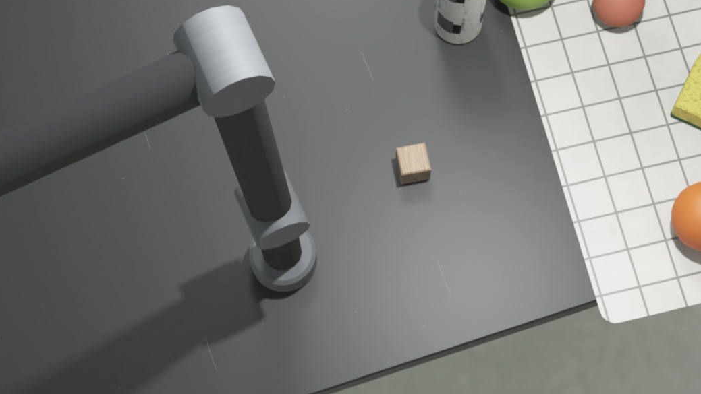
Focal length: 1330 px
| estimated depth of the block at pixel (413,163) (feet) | 4.6 |
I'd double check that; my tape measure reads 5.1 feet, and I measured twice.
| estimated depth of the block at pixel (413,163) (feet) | 5.1 |
